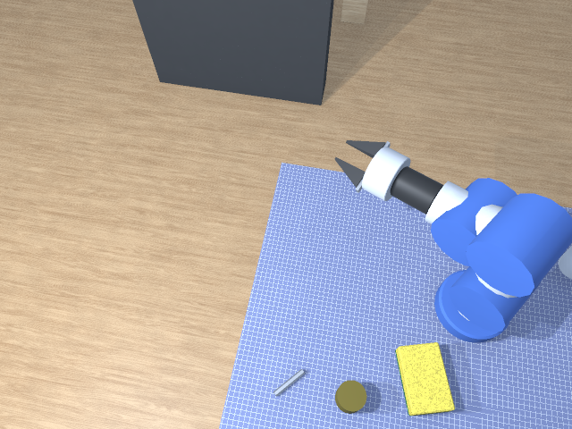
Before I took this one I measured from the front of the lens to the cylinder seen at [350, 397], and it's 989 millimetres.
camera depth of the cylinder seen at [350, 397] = 989 millimetres
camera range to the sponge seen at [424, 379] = 1015 millimetres
